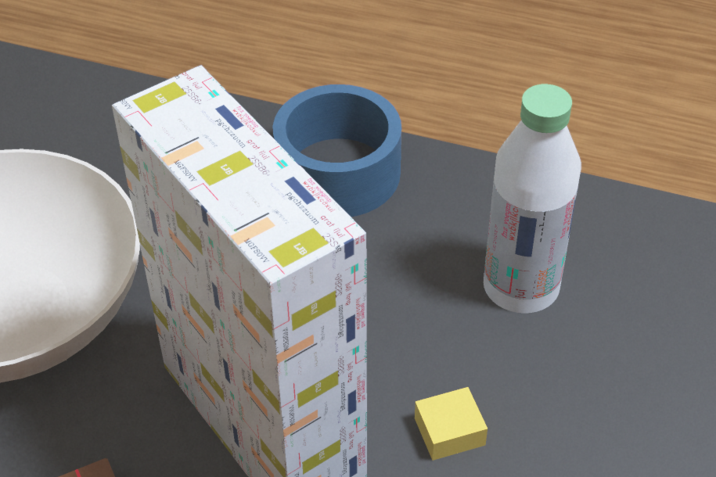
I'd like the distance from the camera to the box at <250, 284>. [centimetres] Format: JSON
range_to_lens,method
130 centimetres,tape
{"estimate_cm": 130}
